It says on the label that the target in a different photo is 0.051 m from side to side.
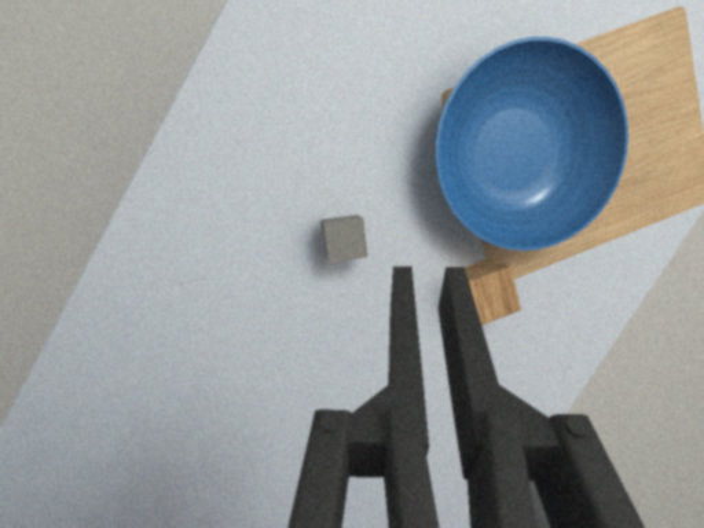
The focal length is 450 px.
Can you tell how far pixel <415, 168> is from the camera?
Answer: In camera coordinates, pixel <415, 168> has a depth of 0.434 m.
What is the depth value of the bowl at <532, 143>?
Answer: The distance from the camera to the bowl at <532, 143> is 0.443 m.
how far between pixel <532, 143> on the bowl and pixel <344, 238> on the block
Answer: Straight-line distance, pixel <532, 143> on the bowl to pixel <344, 238> on the block: 0.213 m.
